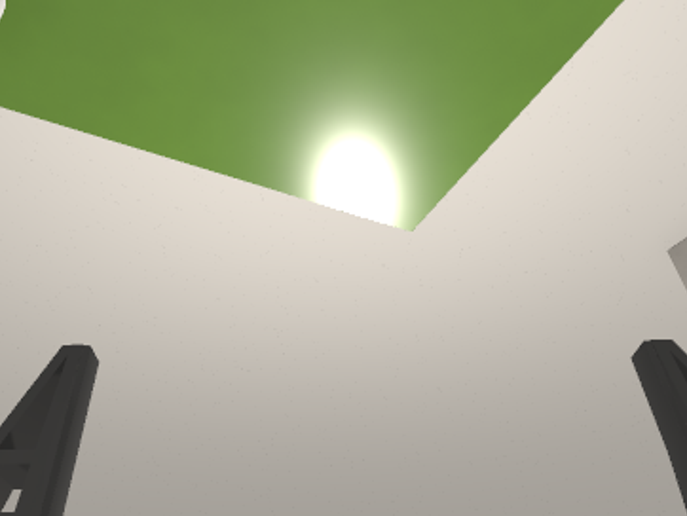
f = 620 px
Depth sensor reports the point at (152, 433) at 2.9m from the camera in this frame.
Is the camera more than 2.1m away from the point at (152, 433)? Yes
